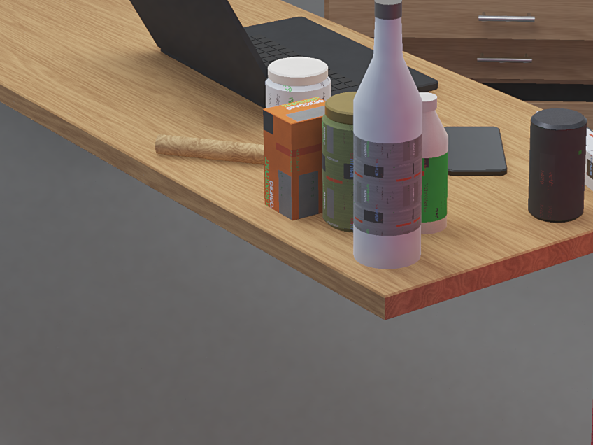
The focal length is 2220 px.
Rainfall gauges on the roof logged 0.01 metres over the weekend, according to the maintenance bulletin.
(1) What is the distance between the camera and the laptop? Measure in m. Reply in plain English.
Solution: Estimated at 2.9 metres.
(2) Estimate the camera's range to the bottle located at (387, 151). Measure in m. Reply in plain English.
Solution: The camera is 2.43 metres from the bottle located at (387, 151).
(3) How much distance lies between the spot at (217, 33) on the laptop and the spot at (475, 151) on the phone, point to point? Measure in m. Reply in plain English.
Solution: Just about 0.38 metres.
